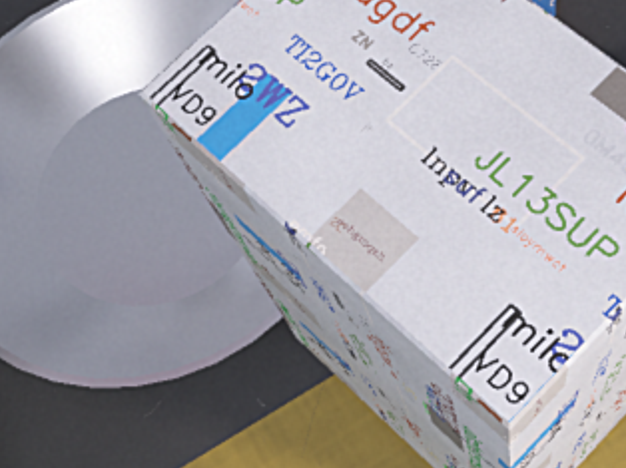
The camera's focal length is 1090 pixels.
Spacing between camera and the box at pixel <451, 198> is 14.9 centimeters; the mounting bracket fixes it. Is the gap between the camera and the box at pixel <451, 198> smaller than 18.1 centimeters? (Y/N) Y
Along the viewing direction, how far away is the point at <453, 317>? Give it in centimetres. 14.3
